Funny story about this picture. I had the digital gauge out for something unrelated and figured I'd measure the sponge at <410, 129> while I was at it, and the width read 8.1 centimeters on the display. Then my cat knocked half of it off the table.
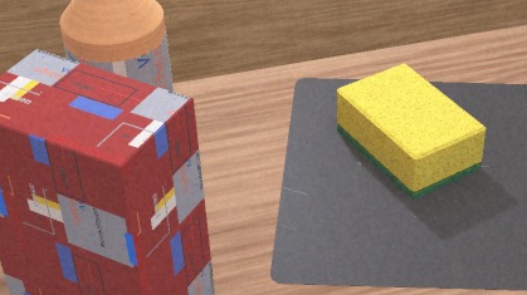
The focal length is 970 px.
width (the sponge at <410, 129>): 8.1 centimeters
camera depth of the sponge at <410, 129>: 76.7 centimeters
